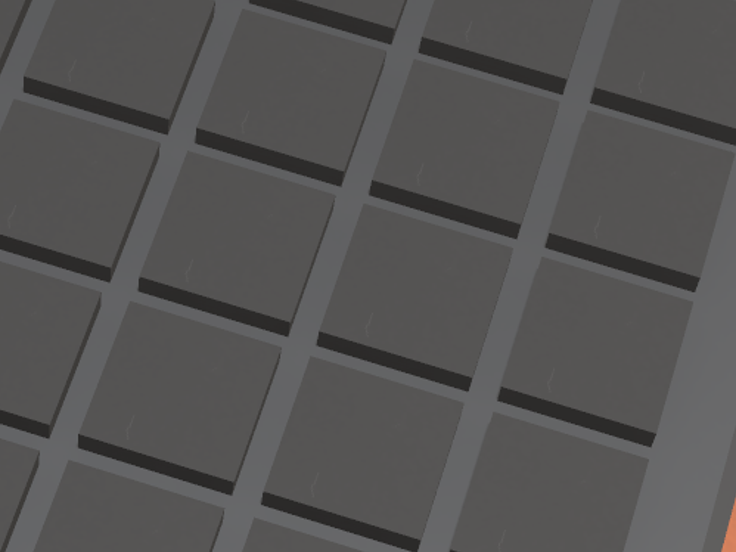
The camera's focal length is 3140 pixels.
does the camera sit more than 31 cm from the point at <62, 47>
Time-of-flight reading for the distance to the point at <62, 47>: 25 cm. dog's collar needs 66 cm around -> no
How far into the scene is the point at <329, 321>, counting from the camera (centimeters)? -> 24 cm
